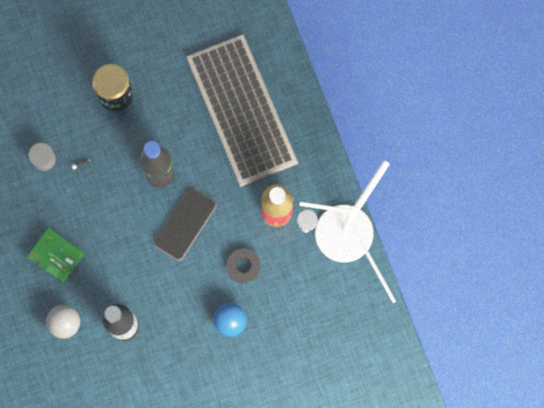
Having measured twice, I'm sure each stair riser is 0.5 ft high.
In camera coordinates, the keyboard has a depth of 9.7 ft.
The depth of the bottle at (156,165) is 9.1 ft.
